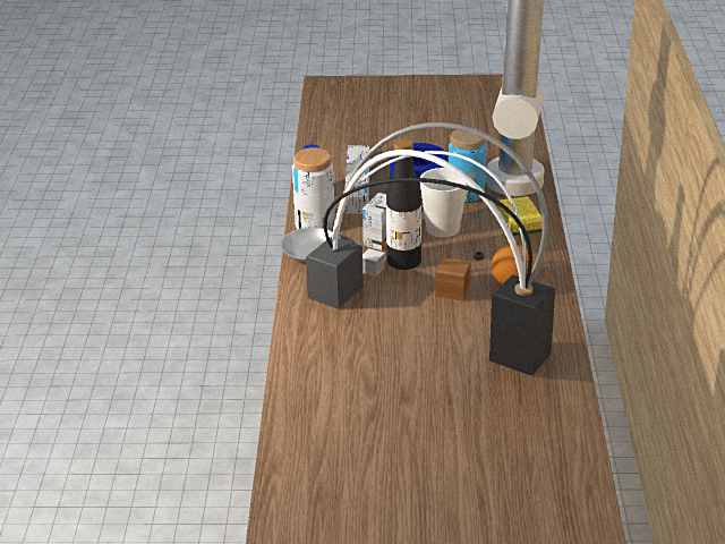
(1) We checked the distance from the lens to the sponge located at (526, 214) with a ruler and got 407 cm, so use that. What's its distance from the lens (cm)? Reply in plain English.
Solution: The distance from the camera to the sponge located at (526, 214) is 407 cm.
